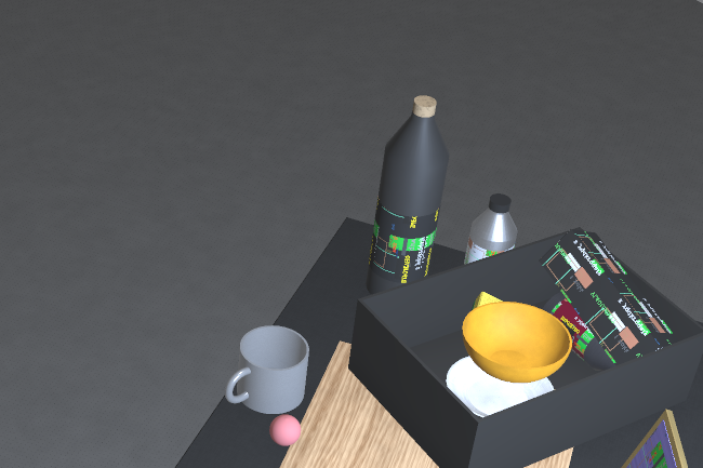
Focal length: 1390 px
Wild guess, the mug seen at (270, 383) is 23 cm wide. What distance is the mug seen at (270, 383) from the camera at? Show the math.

Actual size ≈ 9.0 cm
Opposite edges: (239, 359), (305, 380)
Size in pixels = √((305 − 239)² + (380 − 359)²) = 69 px
Depth = focal length × actual size / size in pixels = 1390 × 9.0 / 69 = 181.3 cm
